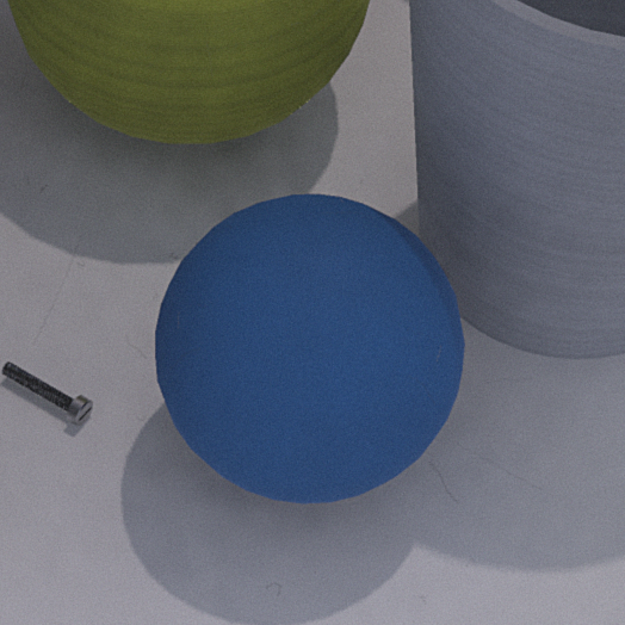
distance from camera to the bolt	16.6 inches
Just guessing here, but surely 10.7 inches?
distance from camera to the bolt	16.6 inches
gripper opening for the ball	2.2 inches
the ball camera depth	14.5 inches
